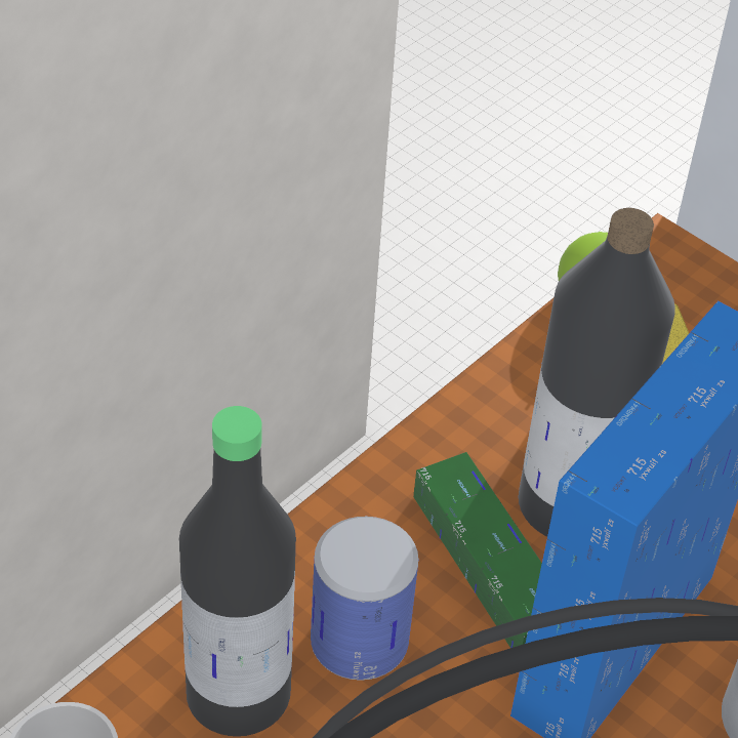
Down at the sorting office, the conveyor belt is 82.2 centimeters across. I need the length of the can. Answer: 12.6 centimeters.
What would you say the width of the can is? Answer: 7.1 centimeters.
